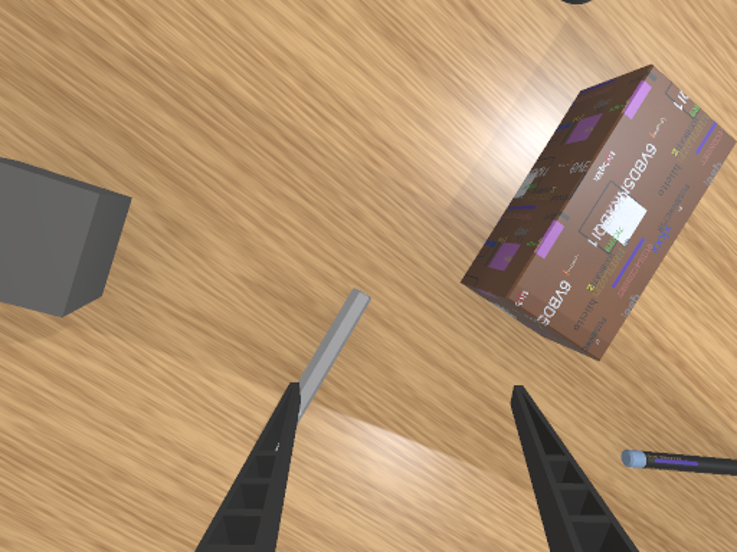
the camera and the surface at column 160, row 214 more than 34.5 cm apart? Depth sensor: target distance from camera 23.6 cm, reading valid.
no

